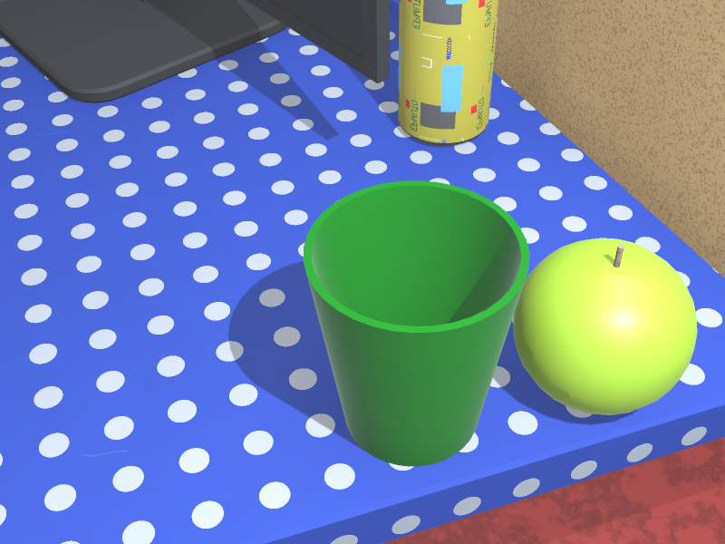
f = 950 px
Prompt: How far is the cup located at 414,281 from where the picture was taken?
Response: 0.397m.

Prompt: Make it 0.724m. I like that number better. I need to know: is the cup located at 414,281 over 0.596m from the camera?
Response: No.

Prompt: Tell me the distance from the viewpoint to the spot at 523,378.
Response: 0.418m.

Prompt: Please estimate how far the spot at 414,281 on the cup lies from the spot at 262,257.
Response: 0.11m.

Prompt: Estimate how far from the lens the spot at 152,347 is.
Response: 0.435m.

